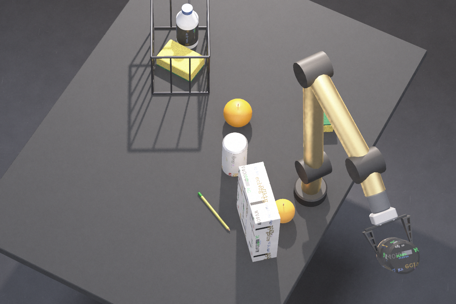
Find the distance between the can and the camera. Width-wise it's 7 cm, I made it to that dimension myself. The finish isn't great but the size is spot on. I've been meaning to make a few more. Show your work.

Real span ~ 7.0 cm, as given
Edges: (222, 154), (247, 155)
Span in the image = sqrt((247 - 222)**2 + (155 - 154)**2) = 25 px
Focal length ~ 1470 px
Distance from the camera = focal length * real span / span in the image = 1470 * 7.0 / 25 = 411.6 cm
